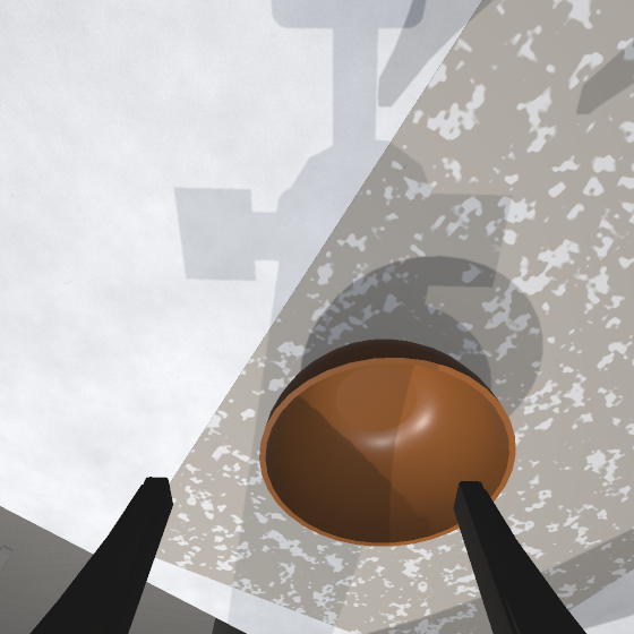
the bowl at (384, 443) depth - 0.27 meters.
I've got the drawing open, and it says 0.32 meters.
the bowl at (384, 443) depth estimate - 0.32 meters.
